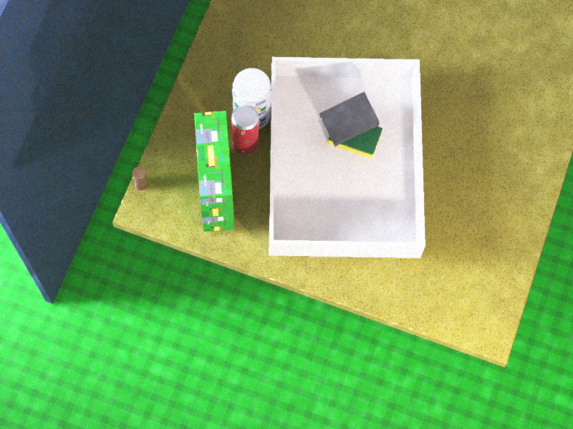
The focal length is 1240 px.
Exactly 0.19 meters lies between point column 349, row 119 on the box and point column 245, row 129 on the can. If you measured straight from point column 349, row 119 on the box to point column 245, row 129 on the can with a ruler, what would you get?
0.19 meters.
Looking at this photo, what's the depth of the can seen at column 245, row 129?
2.11 meters.
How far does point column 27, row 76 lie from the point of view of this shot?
2.22 meters.
